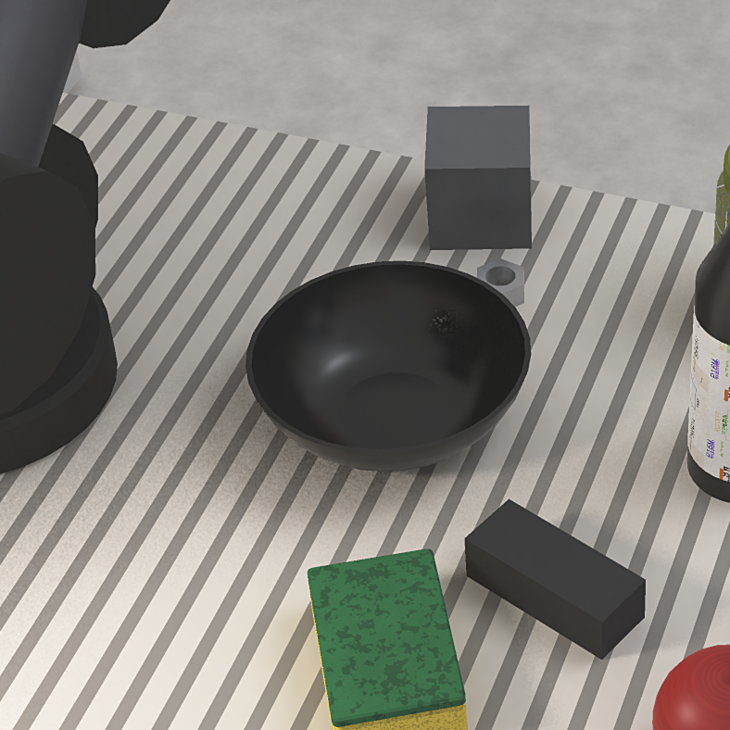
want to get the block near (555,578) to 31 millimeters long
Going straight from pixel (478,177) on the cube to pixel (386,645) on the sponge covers 312 millimeters.
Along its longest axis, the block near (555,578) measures 88 millimeters.
